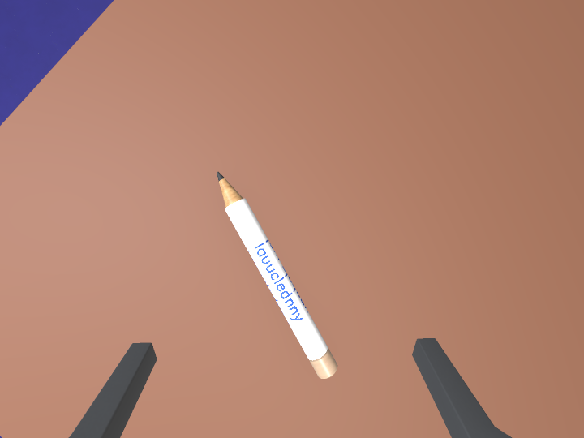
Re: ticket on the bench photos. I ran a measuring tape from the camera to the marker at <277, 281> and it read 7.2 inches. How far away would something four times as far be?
That comes to 28.8 inches.
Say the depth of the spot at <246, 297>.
It's 7.8 inches away.
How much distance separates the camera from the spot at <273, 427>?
That's 7.9 inches.
